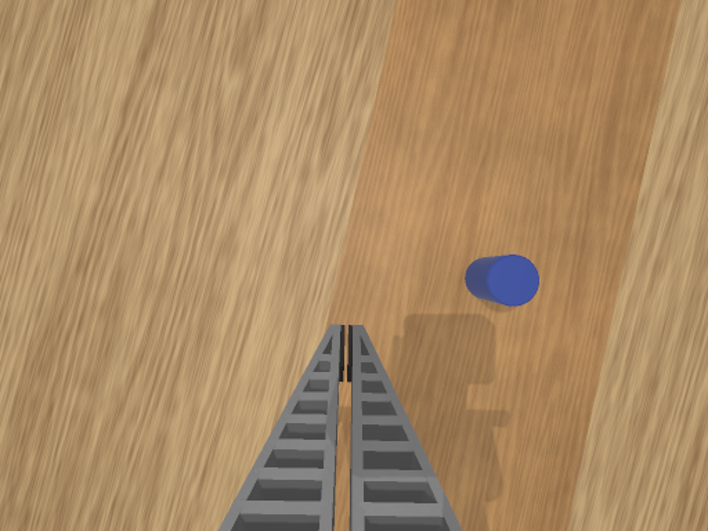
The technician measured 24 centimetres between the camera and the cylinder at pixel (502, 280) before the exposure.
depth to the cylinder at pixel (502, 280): 24 centimetres
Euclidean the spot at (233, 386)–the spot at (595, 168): 31 centimetres
